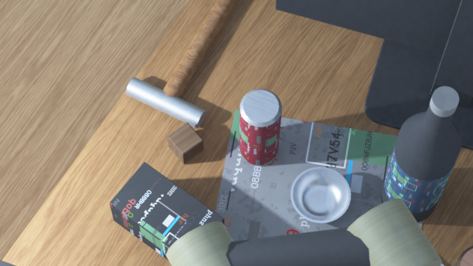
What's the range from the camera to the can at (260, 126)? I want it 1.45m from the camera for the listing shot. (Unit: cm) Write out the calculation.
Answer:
True size ≈ 5.1 cm
Edges: (240, 126), (279, 127)
Apparent size = √((279 - 240)² + (127 - 126)²) = 39 px
Focal length ≈ 1240 px
Depth = focal length · true size / apparent size = 1240 · 5.1 / 39 = 162.2 cm
